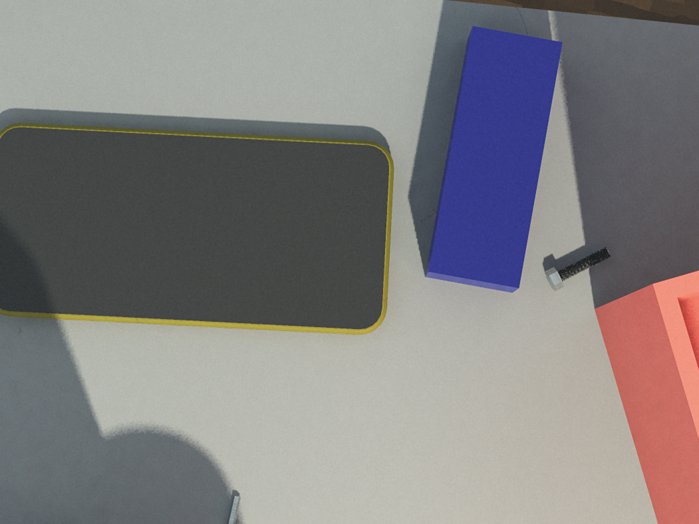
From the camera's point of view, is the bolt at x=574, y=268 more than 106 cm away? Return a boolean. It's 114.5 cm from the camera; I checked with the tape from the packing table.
True.

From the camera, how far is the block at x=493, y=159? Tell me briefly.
The depth is 111.7 cm.

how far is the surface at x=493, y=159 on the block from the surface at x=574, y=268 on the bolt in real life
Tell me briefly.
It comes to 7 cm.

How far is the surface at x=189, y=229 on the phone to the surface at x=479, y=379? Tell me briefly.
It comes to 15.3 cm.

